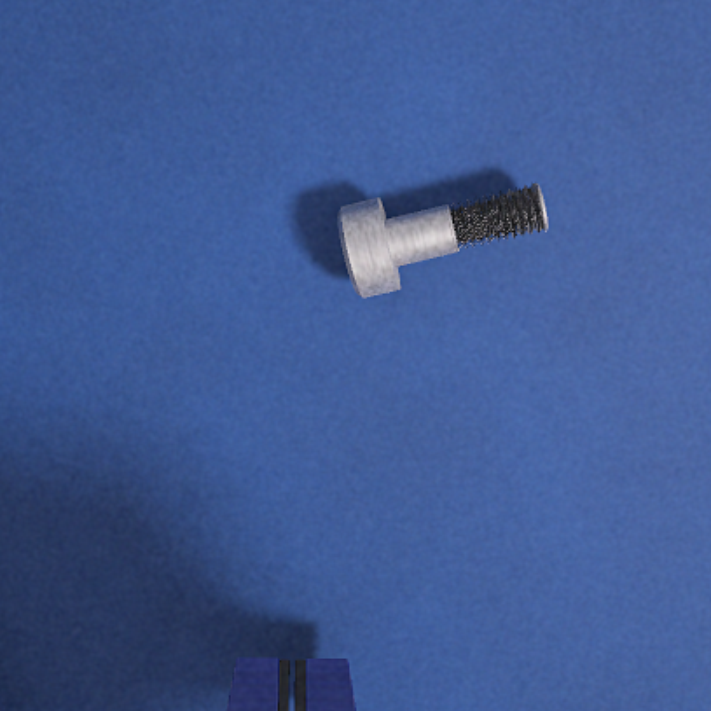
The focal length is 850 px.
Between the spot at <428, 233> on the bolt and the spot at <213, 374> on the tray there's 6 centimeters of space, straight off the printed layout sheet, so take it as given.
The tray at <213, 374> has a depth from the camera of 19 centimeters.
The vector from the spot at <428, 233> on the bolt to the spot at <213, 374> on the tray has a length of 6 centimeters.
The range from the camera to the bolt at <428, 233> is 17 centimeters.
